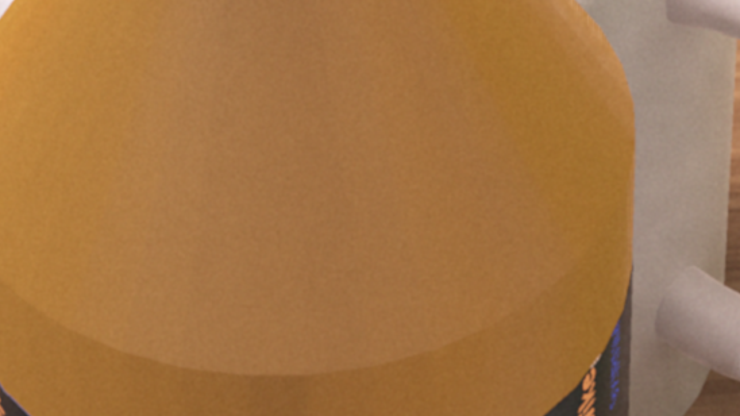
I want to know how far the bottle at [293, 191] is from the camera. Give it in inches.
~13.1 in.
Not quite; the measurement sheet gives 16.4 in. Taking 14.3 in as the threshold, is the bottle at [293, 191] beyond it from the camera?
Yes.
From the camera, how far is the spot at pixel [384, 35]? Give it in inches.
~16.4 in.
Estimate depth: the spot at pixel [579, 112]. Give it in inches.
~17.2 in.
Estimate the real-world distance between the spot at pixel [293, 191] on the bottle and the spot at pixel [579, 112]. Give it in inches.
~1.6 in.
